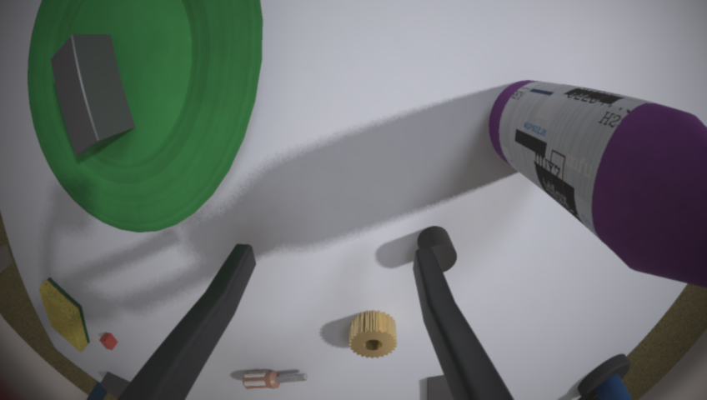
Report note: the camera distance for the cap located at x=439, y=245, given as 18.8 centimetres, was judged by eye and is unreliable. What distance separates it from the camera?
16.1 centimetres.
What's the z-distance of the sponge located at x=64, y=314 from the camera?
23.1 centimetres.
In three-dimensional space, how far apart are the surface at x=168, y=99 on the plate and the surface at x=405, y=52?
14.2 centimetres.
